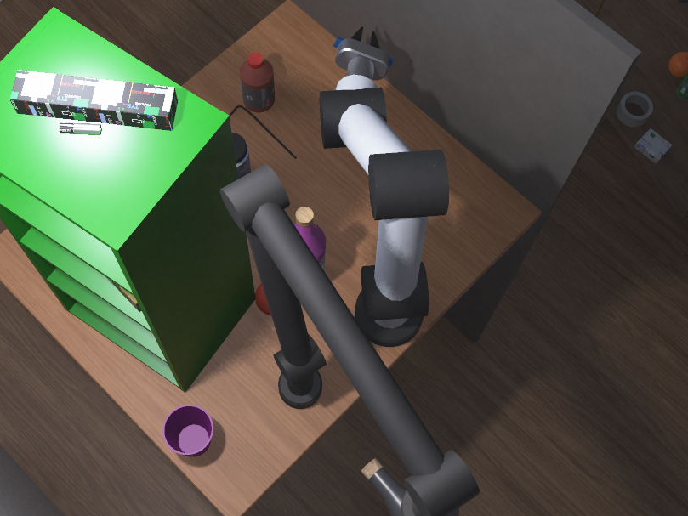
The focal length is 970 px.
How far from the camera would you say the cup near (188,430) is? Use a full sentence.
In camera coordinates, the cup near (188,430) has a depth of 1779 mm.
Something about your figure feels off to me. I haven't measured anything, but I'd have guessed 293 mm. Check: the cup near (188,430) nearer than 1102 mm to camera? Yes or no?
no
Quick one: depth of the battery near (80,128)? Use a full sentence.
The distance from the camera to the battery near (80,128) is 1196 mm.
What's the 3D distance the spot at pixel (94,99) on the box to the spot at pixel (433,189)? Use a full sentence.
As the crow flies, the spot at pixel (94,99) on the box to the spot at pixel (433,189) is 509 mm.
